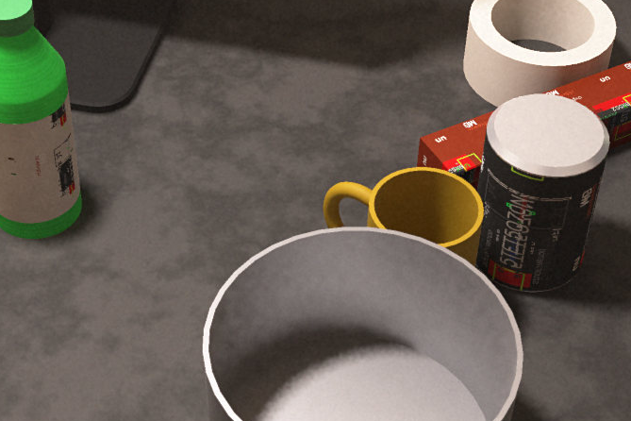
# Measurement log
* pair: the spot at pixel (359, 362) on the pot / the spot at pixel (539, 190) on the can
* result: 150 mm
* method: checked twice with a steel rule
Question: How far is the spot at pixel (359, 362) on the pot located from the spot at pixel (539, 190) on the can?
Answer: 150 mm.

